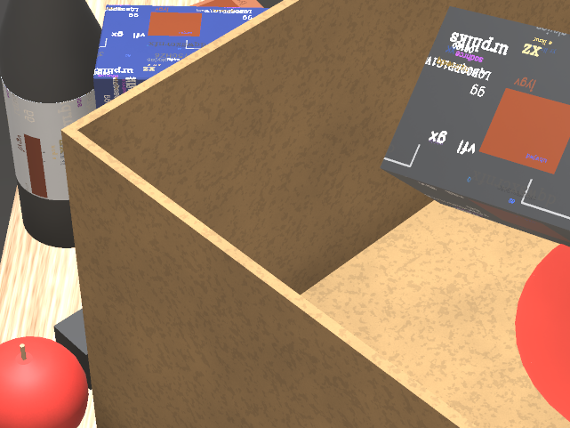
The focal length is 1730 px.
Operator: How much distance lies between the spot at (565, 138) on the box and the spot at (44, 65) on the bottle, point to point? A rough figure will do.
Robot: 30 centimetres
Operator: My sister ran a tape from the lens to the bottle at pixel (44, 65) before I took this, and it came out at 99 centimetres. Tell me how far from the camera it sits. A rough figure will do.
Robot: 99 centimetres
